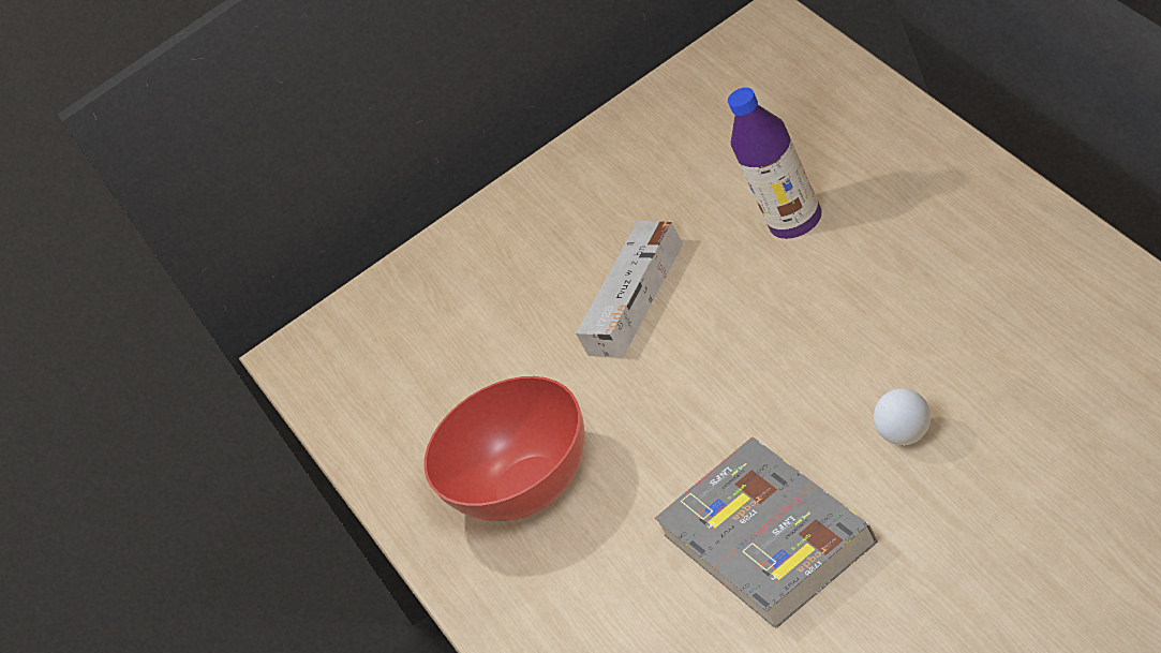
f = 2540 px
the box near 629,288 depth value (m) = 2.81
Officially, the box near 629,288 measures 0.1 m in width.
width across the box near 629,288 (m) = 0.1
